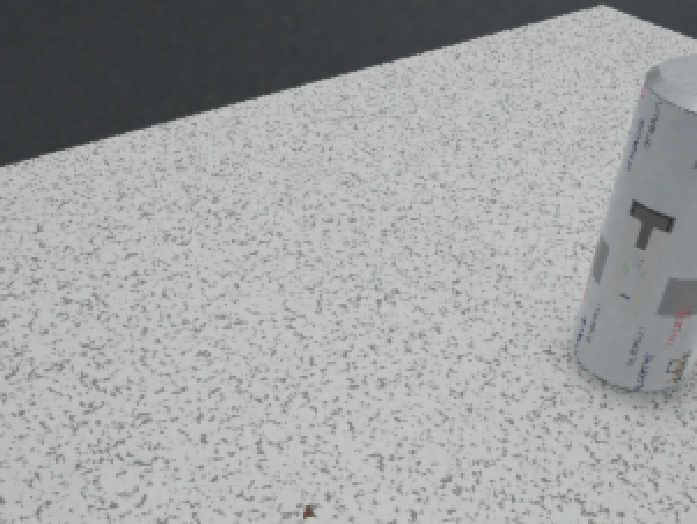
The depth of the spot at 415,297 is 41.7 centimeters.
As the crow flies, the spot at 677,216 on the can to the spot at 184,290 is 22.2 centimeters.
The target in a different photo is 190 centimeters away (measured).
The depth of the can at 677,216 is 31.8 centimeters.
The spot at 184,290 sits 41 centimeters from the camera.
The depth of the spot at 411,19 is 276.6 centimeters.
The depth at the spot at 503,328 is 40.2 centimeters.
